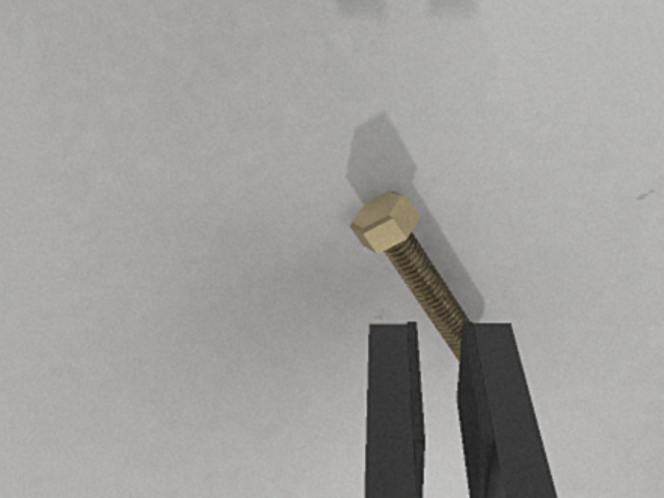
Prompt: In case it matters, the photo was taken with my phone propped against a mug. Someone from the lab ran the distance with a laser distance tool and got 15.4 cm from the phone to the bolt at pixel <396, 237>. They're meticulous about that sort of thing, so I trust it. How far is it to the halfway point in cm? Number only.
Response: 7.7

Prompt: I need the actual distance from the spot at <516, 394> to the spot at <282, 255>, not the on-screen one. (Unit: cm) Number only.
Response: 8.6

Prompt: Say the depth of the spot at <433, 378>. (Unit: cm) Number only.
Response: 19.6

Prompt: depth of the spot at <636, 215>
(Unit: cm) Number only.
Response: 16.2

